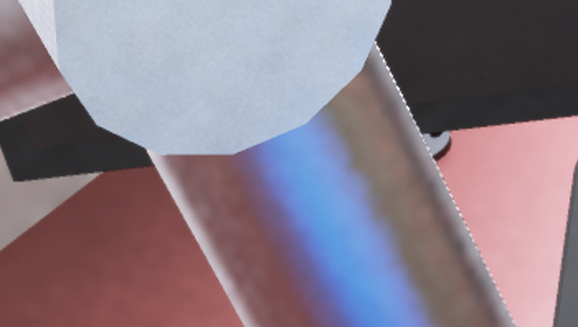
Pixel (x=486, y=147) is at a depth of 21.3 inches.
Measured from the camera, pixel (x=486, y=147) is 21.3 inches away.
